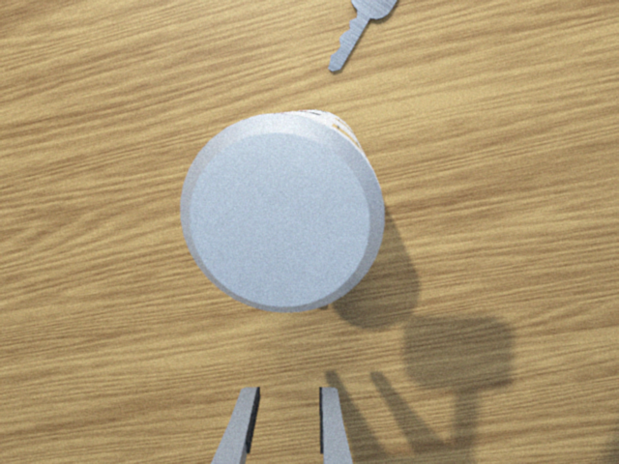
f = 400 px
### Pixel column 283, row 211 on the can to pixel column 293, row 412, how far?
226 millimetres

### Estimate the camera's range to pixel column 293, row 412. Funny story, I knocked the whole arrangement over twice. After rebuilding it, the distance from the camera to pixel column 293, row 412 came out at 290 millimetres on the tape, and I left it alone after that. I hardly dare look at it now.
290 millimetres

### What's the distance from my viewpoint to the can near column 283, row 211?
101 millimetres

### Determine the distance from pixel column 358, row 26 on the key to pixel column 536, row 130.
113 millimetres

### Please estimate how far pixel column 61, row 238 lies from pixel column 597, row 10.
335 millimetres

